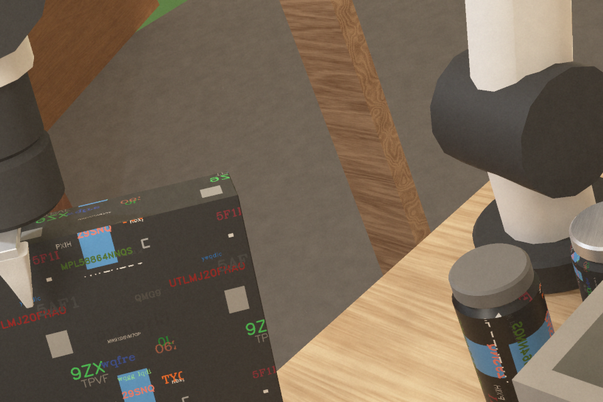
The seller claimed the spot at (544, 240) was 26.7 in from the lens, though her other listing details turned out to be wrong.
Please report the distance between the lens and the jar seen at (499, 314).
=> 25.9 in.
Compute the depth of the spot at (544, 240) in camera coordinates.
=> 33.4 in.
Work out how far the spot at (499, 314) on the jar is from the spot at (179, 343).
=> 8.5 in.
